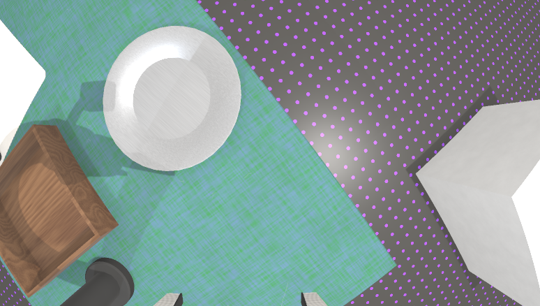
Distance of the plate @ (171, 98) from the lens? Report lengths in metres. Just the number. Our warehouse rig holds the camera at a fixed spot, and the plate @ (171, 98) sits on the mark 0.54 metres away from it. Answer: 0.54
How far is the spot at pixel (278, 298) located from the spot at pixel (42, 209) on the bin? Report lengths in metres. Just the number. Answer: 0.571
